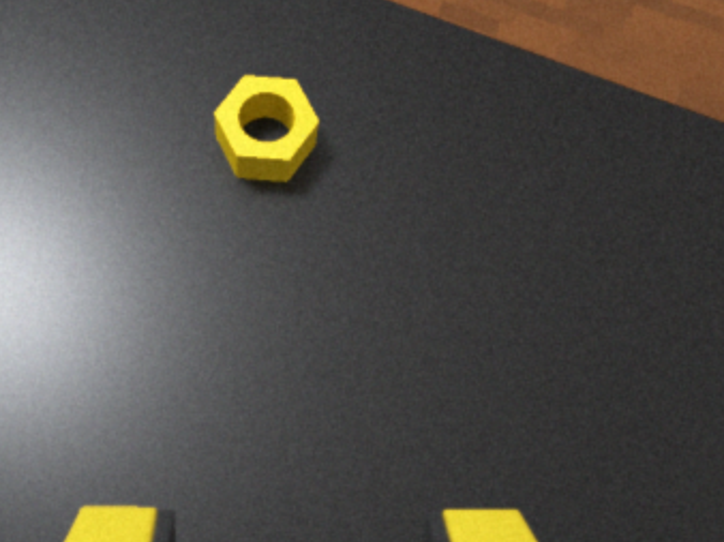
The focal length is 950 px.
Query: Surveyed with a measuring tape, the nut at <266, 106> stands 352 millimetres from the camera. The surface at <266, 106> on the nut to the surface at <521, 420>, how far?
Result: About 145 millimetres
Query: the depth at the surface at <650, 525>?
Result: About 318 millimetres
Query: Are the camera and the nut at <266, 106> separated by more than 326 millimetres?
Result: Yes
